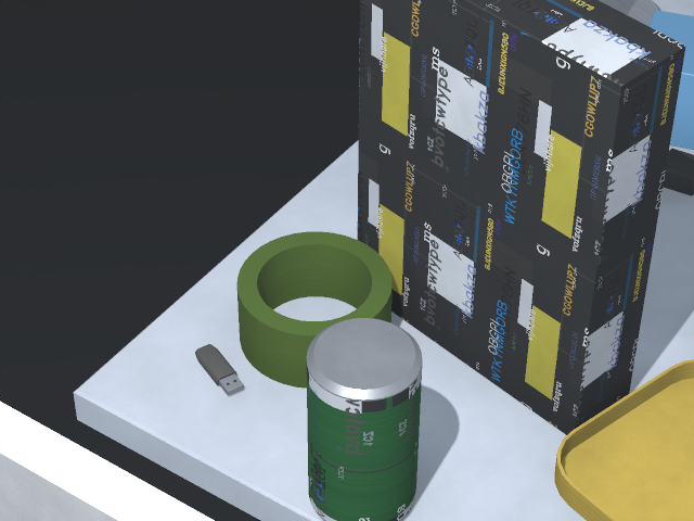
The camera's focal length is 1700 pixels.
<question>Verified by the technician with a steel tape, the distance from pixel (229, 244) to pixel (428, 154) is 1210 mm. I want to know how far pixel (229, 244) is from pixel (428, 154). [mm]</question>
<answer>As the crow flies, pixel (229, 244) to pixel (428, 154) is 1210 millimeters.</answer>
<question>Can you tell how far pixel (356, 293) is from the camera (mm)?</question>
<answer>The camera depth at pixel (356, 293) is 1177 millimeters.</answer>
